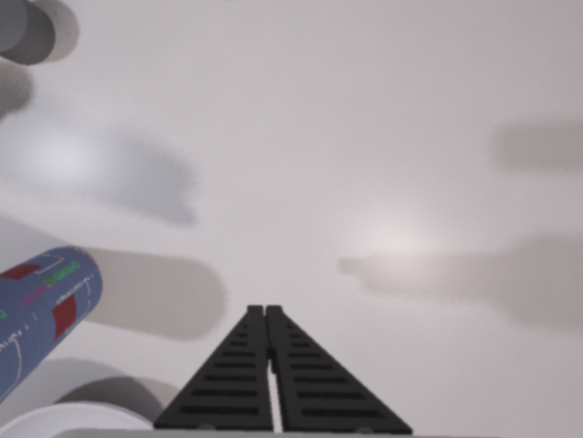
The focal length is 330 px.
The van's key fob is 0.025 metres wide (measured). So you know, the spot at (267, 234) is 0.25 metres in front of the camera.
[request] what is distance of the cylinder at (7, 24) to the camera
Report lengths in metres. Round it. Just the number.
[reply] 0.17
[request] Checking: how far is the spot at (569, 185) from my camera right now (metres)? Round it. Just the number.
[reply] 0.28
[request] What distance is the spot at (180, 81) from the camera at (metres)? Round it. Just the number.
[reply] 0.22
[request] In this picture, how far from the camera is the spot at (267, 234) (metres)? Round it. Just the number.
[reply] 0.25
